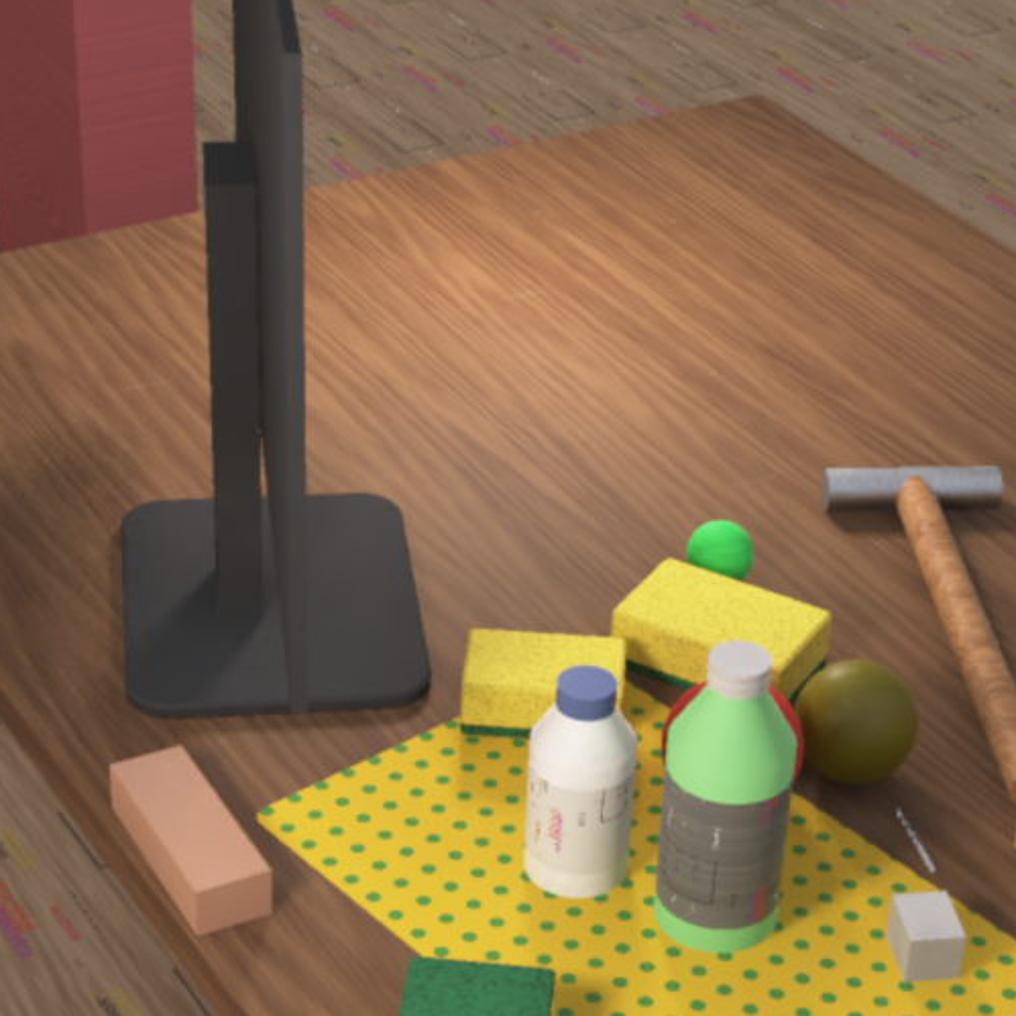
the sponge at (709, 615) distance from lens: 5 feet
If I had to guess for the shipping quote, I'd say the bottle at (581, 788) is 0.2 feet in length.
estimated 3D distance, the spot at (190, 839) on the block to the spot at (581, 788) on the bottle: 0.6 feet
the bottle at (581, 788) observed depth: 4.4 feet
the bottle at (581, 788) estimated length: 0.4 feet
